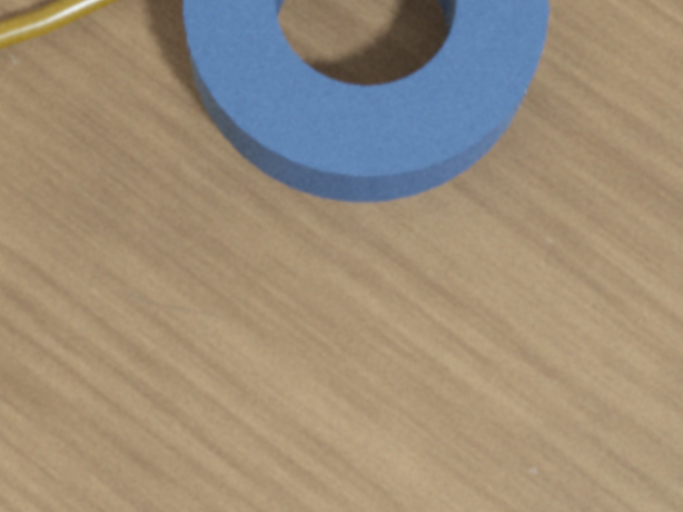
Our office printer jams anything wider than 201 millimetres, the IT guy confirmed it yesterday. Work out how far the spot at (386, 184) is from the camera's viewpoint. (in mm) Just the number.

317

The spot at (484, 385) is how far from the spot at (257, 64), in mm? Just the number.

70

